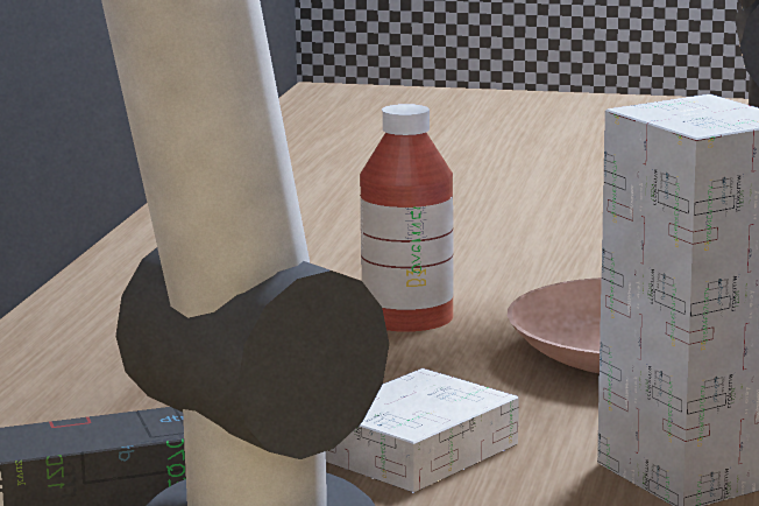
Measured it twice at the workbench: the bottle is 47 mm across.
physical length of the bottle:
118 mm
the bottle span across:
47 mm
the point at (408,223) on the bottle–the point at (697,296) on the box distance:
258 mm
